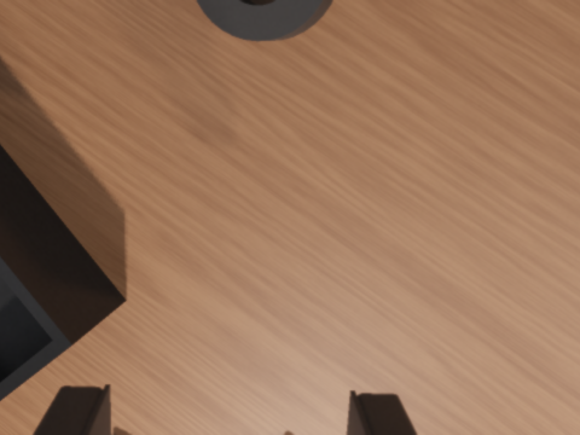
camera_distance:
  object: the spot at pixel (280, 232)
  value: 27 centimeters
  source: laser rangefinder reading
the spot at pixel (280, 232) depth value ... 27 centimeters
